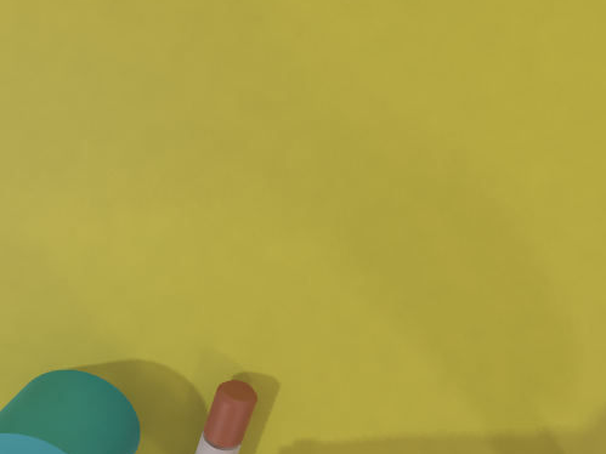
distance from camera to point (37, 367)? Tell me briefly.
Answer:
0.148 metres from the camera.
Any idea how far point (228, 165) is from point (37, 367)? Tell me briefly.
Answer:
About 0.068 metres.
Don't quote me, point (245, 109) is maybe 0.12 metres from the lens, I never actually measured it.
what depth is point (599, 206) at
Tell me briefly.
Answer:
0.12 metres.
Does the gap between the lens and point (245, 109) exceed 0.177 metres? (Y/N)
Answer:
N.
